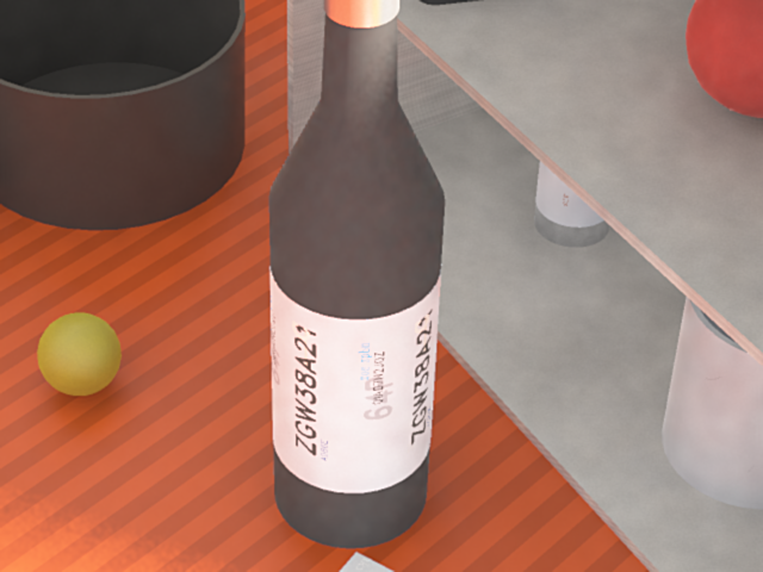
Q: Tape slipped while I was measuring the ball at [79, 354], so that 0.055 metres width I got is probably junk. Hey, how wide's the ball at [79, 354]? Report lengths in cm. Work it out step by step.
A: Depth: about 95.4 cm
Edges: (50, 383), (108, 325)
Size in pixels = sqrt((108 - 50)^2 + (383 - 325)^2) = 82 px
Focal length: about 1870 px
Real size = depth * size in pixels / focal length = 95.4 * 82 / 1870 = 4.2 cm
